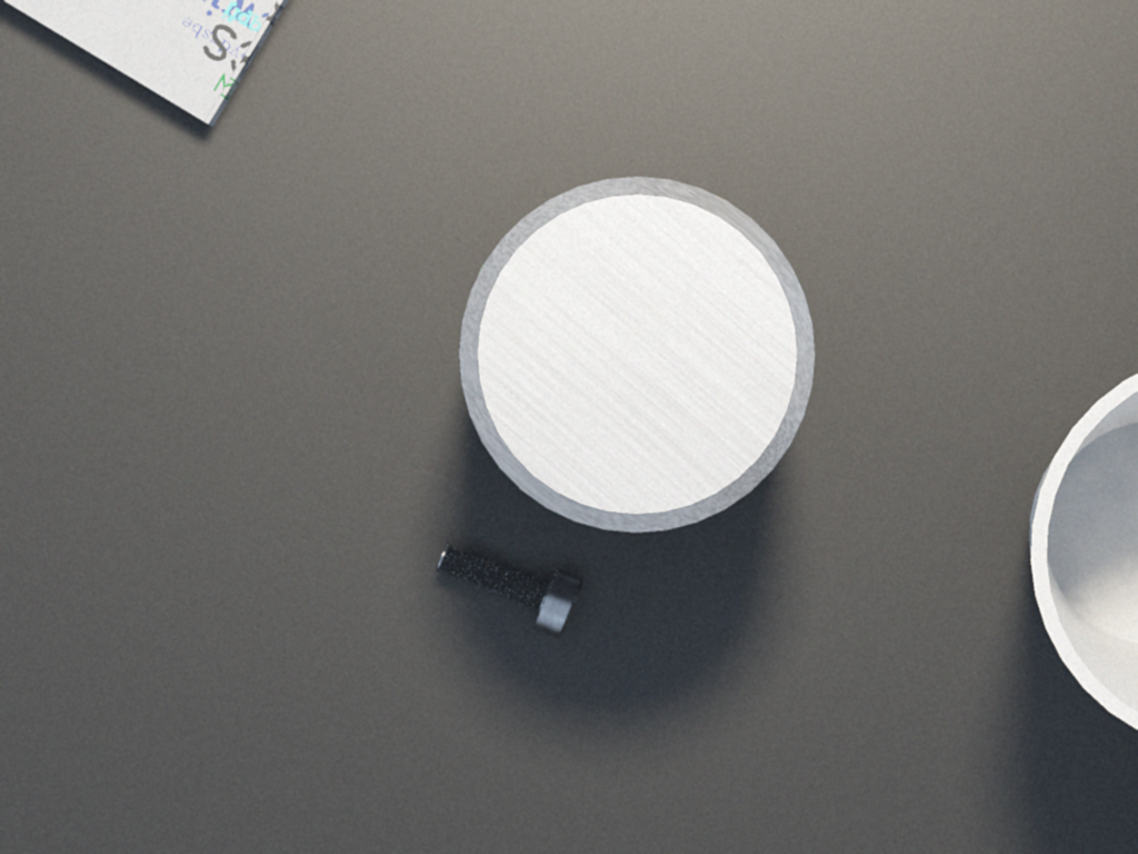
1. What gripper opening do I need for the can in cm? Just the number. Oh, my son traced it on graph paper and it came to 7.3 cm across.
7.3
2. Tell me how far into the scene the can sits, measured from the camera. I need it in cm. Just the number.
82.7
